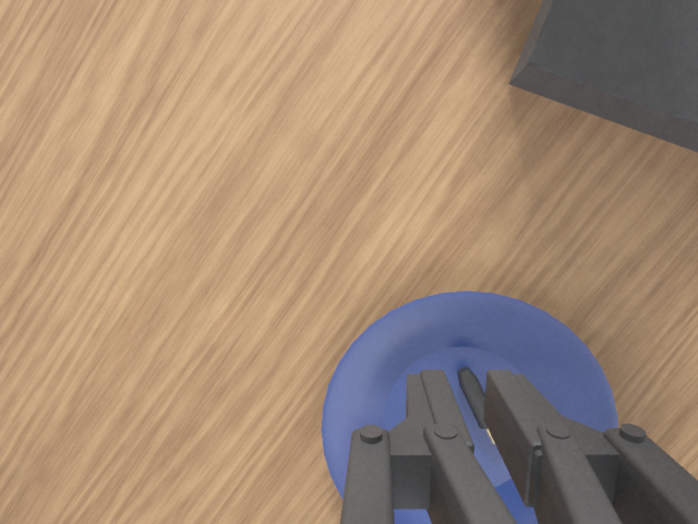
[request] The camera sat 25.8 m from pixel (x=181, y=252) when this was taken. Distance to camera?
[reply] That 25.8 m doesn't fit this picture. I'd estimate 25.8 cm.
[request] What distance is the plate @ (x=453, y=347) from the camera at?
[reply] ~24.6 cm
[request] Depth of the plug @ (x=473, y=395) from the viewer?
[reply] ~23.8 cm
